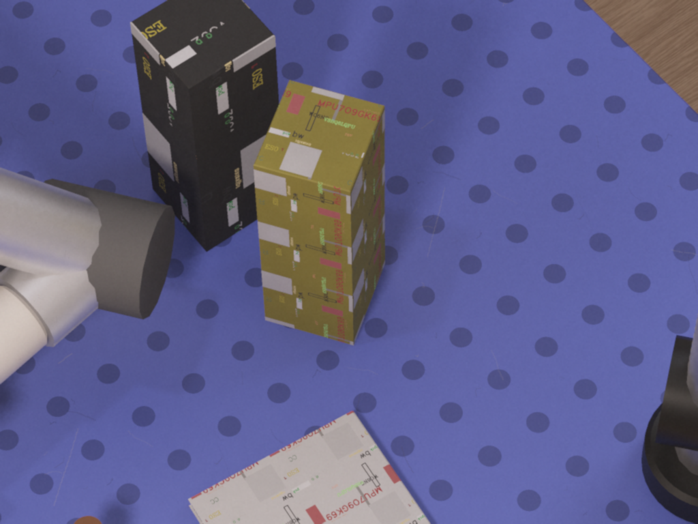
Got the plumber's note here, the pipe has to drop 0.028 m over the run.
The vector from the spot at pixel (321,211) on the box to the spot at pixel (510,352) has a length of 0.22 m.
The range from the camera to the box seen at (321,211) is 1.89 m.
